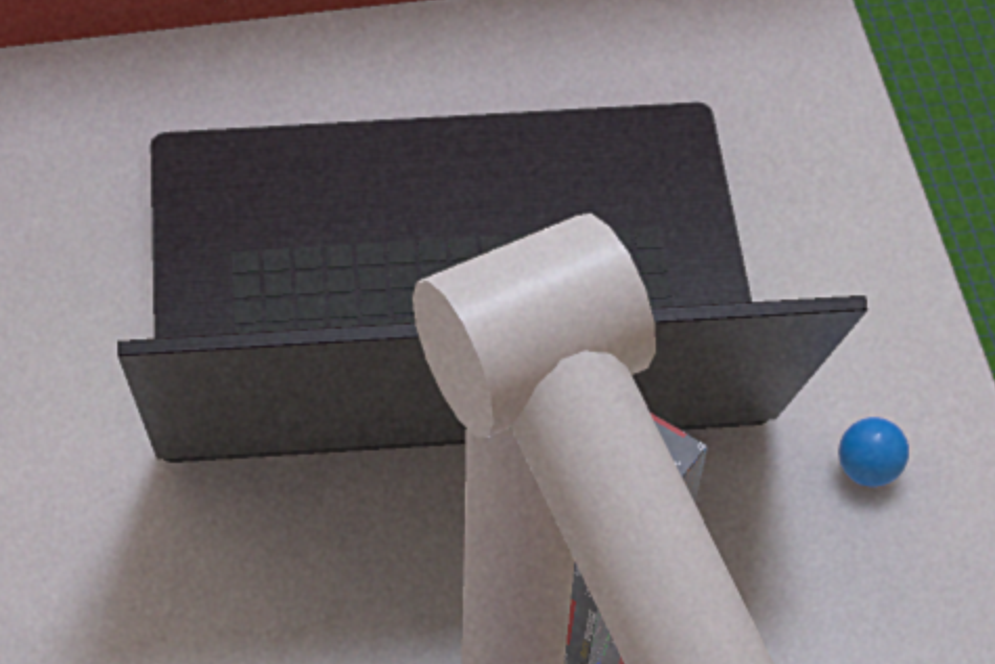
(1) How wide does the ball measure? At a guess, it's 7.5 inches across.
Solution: 1.5 inches
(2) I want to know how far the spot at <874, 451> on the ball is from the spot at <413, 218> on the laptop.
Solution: 12.6 inches
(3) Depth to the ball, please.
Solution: 47 inches
